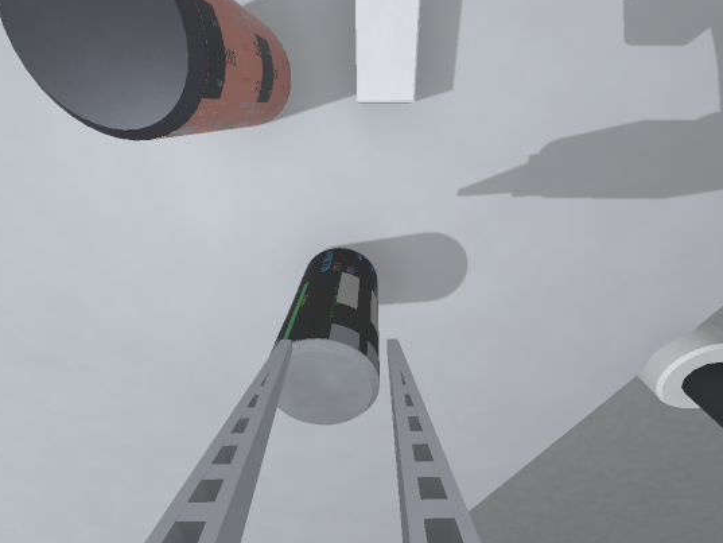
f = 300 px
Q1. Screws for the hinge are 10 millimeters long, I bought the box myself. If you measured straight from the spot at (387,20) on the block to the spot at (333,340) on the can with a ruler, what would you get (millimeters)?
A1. 166 millimeters

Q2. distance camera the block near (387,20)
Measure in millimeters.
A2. 143 millimeters

